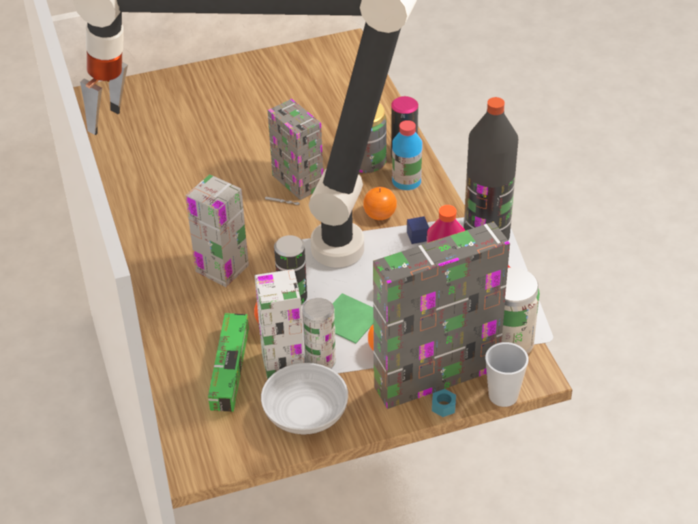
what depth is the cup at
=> approx. 2.22m
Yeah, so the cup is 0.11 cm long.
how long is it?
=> About 0.11m, going by the photo. Is 0.11 cm a typo?
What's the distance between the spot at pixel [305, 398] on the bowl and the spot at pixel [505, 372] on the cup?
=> approx. 0.34m
